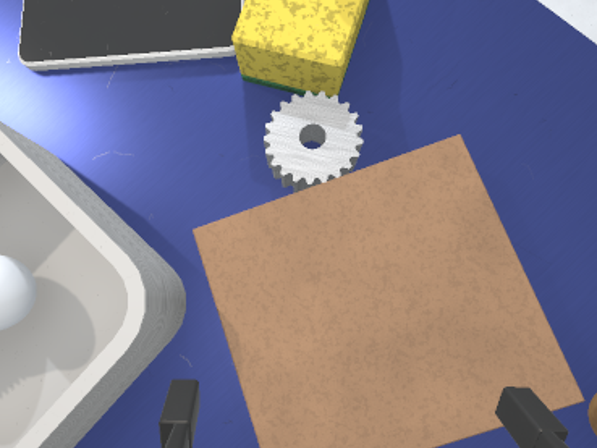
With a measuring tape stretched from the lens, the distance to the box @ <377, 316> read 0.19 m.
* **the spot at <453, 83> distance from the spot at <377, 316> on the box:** 0.15 m.
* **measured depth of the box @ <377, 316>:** 0.19 m.
